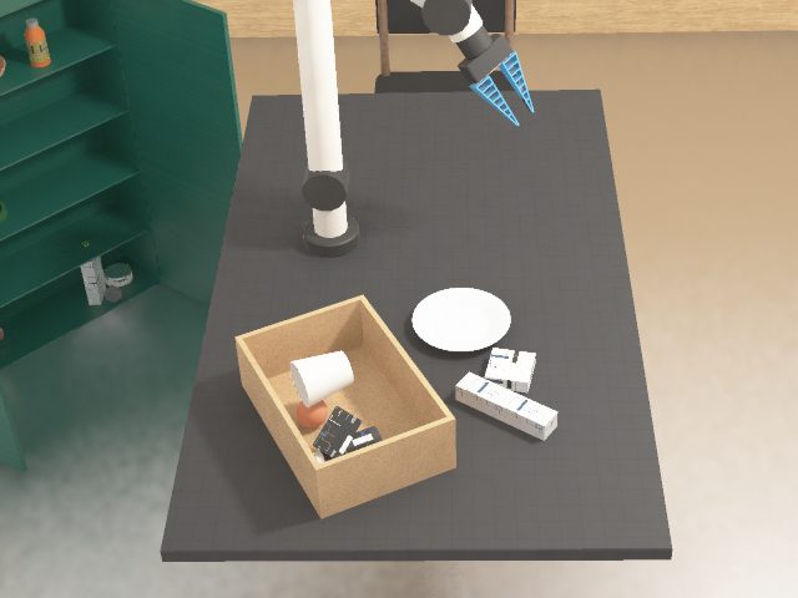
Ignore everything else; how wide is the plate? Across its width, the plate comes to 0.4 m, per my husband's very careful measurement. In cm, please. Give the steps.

True span ≈ 40.0 cm (given)
Answer: 40.0 cm
